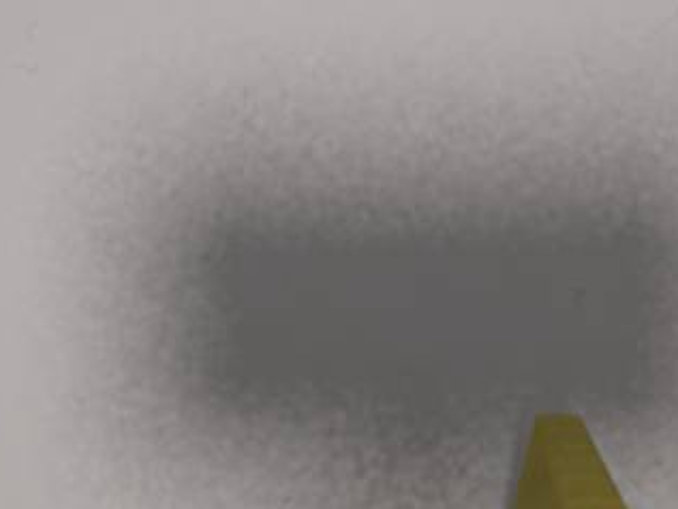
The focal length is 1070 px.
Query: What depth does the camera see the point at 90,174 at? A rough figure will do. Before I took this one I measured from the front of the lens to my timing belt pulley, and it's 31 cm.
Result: 14 cm.
